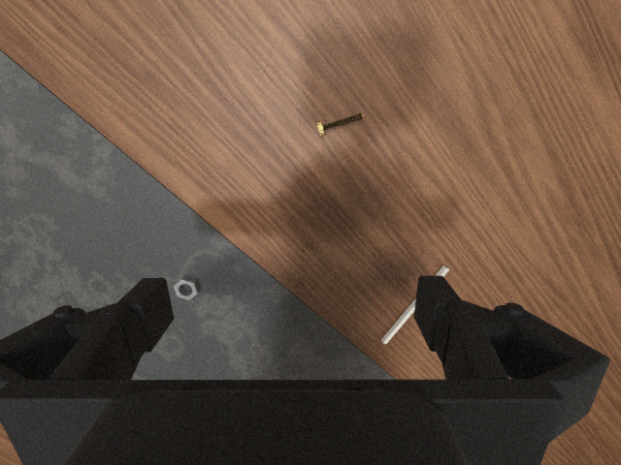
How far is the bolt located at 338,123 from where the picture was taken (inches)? 7.6 inches
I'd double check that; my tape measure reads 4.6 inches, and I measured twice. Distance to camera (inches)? 4.6 inches
